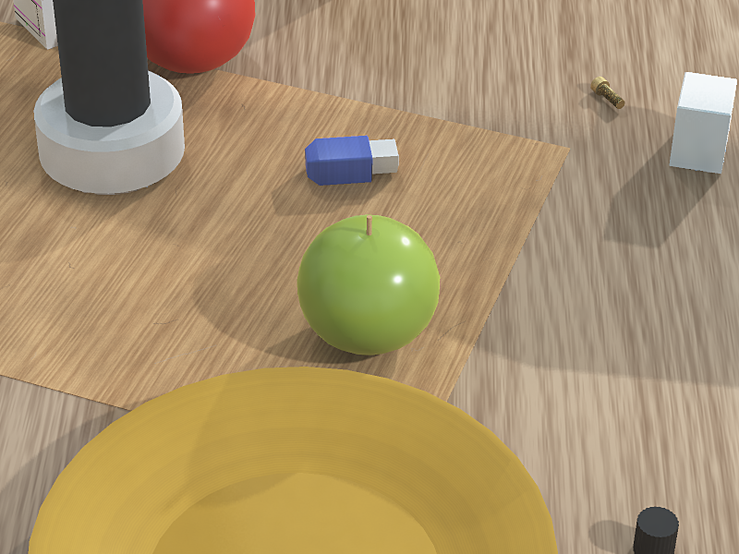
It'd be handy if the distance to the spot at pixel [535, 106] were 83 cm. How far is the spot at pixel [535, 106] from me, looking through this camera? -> In camera coordinates, the spot at pixel [535, 106] has a depth of 107.4 cm.
